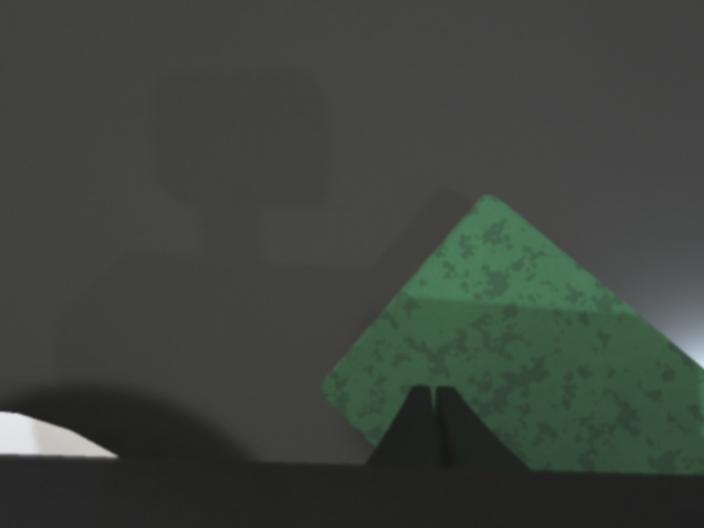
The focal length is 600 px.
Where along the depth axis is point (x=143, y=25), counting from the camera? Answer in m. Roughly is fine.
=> 0.18
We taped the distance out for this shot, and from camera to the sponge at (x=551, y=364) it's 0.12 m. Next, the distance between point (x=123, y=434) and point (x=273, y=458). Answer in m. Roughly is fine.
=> 0.05
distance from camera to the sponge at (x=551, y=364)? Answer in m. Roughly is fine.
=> 0.12
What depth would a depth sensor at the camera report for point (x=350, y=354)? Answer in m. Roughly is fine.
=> 0.13
